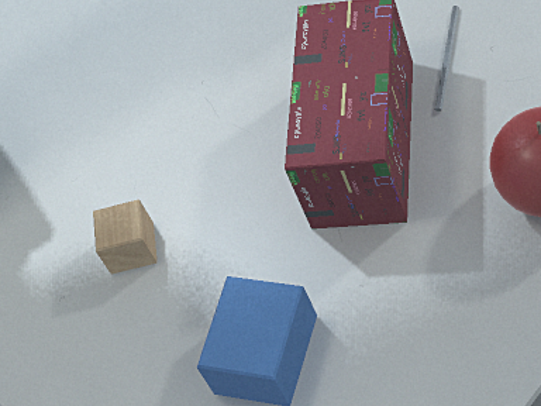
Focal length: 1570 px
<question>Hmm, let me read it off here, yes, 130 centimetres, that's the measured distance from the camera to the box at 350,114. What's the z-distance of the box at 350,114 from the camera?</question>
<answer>130 centimetres</answer>
